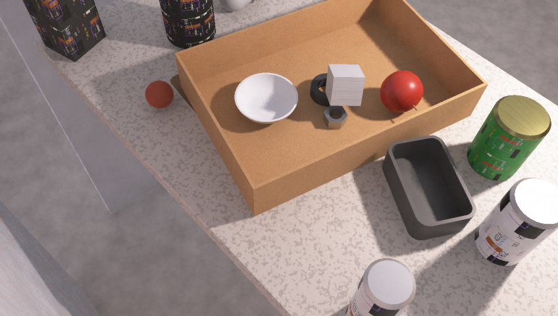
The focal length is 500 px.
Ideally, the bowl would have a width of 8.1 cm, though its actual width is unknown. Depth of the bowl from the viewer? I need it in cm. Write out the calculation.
Physical size ≈ 8.9 cm
Edges: (246, 77), (285, 117)
Size in pixels = √((285 - 246)² + (117 - 77)²) = 56 px
Distance from the camera = focal length · physical size / size in pixels = 500 · 8.9 / 56 = 79.5 cm
